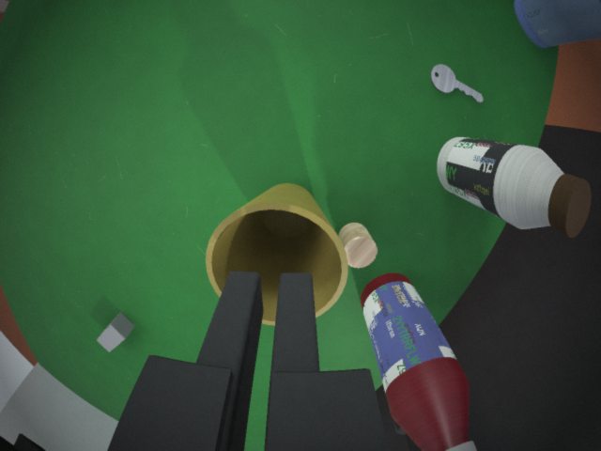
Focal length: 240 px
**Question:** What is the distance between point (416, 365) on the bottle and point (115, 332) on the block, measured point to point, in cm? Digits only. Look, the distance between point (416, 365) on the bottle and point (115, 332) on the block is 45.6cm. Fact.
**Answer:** 45.6

